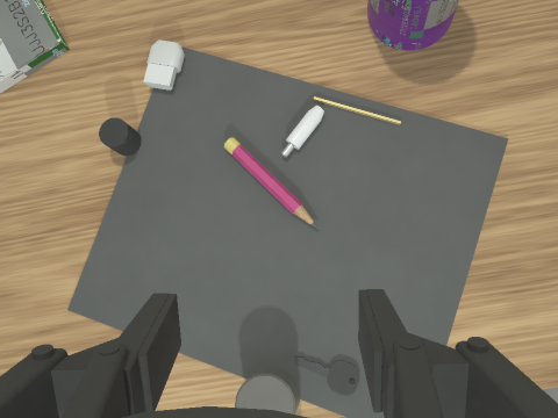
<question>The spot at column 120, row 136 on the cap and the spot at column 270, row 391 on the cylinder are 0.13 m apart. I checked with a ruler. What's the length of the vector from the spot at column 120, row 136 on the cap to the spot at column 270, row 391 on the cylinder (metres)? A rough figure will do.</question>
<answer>0.13 m</answer>
